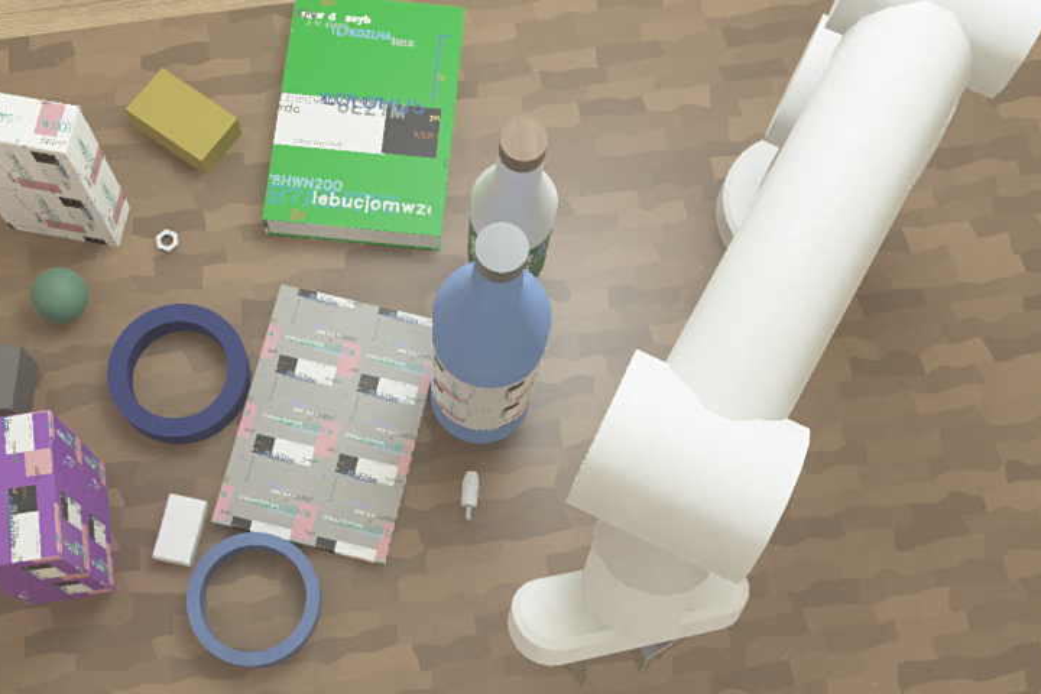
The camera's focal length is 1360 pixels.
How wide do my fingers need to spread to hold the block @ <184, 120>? 5.1 centimeters wide.
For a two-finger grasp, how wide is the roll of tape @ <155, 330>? Something like 10.3 centimeters.
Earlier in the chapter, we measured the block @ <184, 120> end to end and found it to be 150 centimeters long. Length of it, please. That 150 centimeters doesn't fit this picture. I'd estimate 8.2 centimeters.
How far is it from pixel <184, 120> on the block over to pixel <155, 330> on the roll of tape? Approximately 17.3 centimeters.
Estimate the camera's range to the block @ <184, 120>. 108 centimeters.
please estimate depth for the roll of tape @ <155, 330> It's about 103.5 centimeters away.
